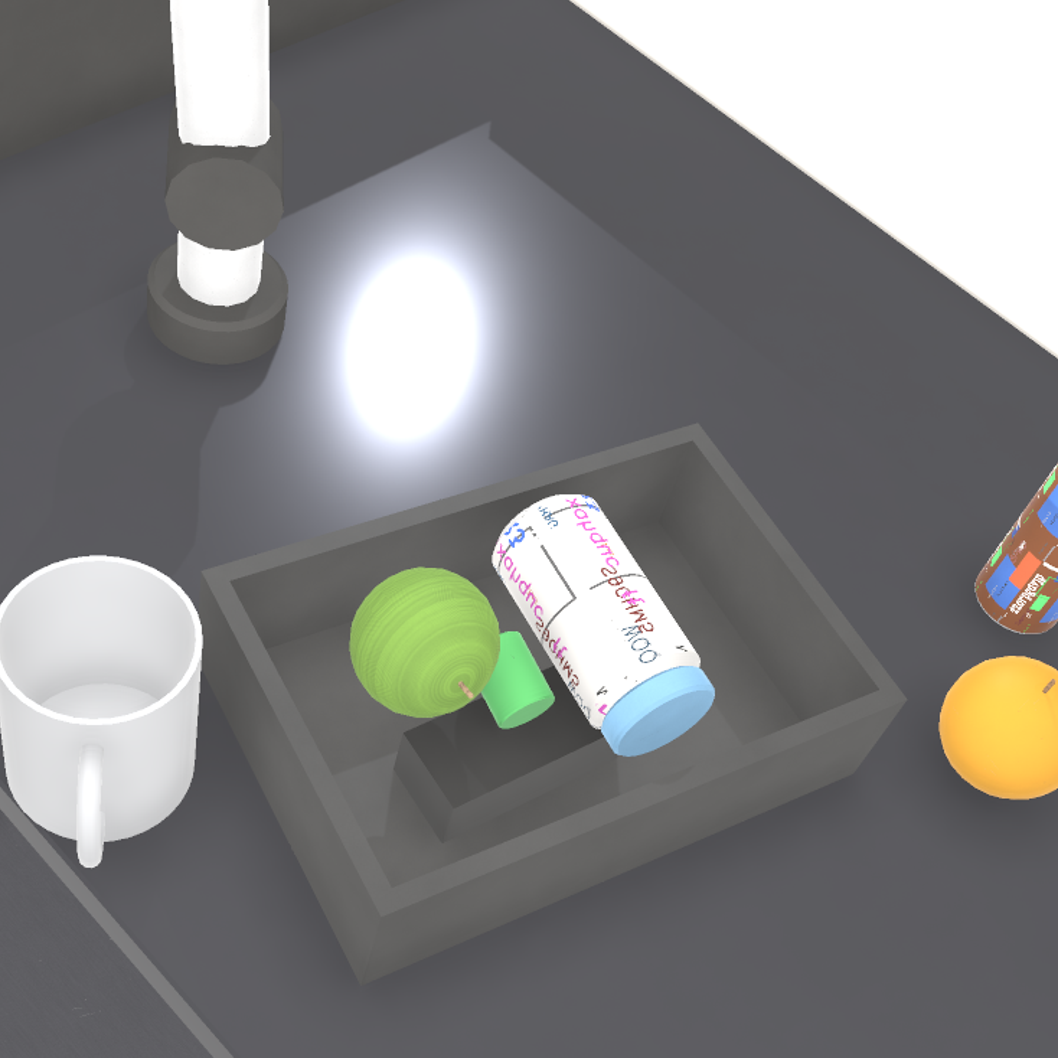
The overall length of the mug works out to 13.7 centimeters.
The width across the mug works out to 8.7 centimeters.
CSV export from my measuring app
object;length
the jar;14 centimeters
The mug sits 81.6 centimeters from the camera.
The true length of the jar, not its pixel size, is 14 centimeters.
